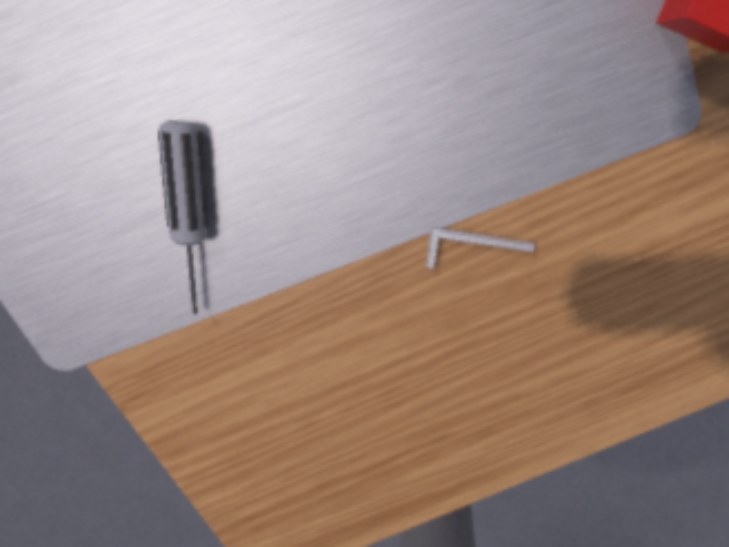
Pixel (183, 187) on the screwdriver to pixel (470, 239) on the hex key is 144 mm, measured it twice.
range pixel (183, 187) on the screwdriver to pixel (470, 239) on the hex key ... 144 mm
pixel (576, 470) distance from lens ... 1189 mm
